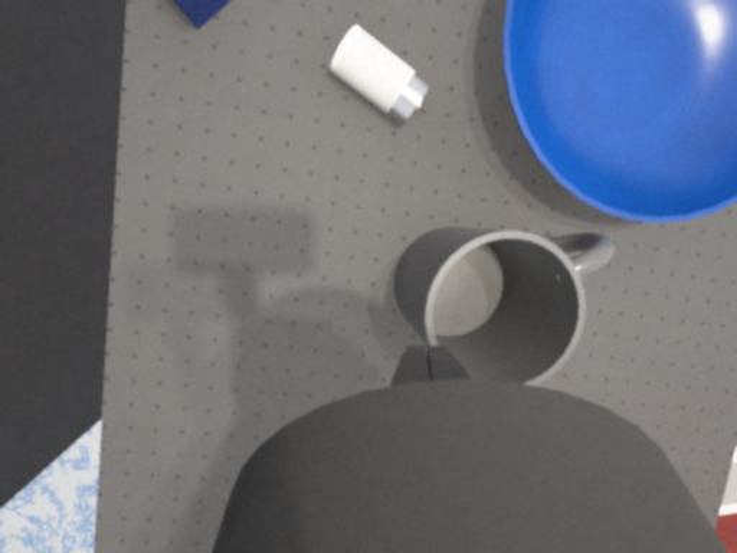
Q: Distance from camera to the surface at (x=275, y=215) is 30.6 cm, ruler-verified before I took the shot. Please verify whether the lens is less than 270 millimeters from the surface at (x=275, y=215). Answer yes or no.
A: no
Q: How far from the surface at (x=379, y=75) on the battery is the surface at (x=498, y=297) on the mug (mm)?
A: approx. 180 millimeters
